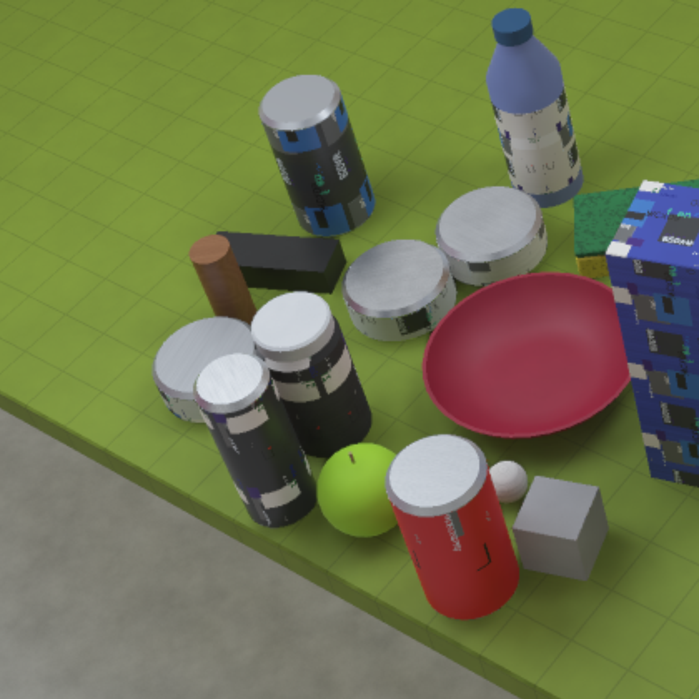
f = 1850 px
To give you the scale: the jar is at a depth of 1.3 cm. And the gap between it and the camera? 1.3 cm can't be right. It looks like about 1.3 metres.
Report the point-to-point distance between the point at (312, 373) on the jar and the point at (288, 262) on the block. 0.2 metres
